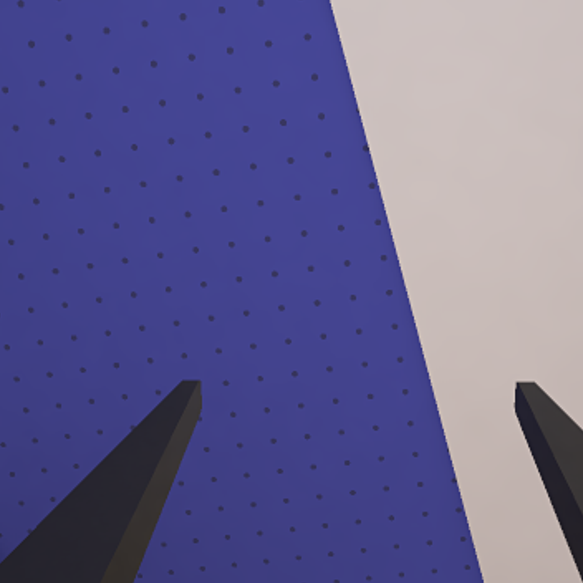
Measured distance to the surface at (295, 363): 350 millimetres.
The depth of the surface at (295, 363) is 350 millimetres.
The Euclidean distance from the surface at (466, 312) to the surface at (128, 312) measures 159 millimetres.
